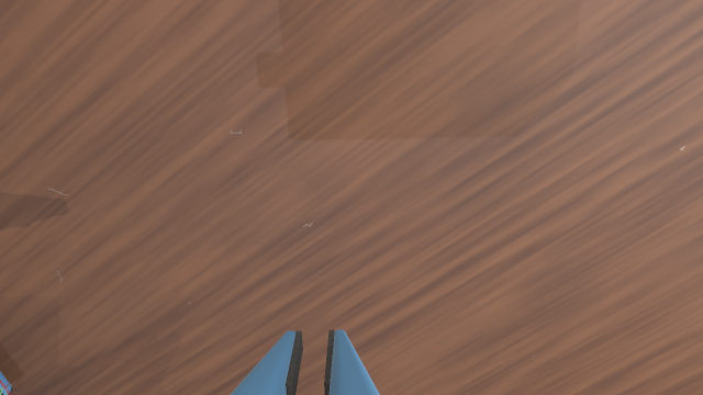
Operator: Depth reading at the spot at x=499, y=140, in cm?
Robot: approximately 19 centimetres
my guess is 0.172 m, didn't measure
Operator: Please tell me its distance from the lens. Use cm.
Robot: approximately 19 centimetres
